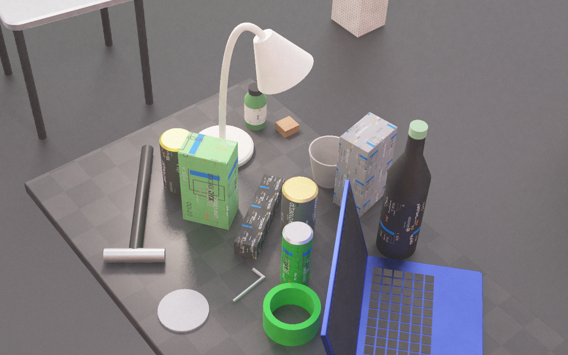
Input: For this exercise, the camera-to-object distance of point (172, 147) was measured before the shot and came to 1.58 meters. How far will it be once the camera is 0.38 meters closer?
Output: That comes to 1.2 meters.
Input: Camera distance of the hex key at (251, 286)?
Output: Depth: 1.5 meters.
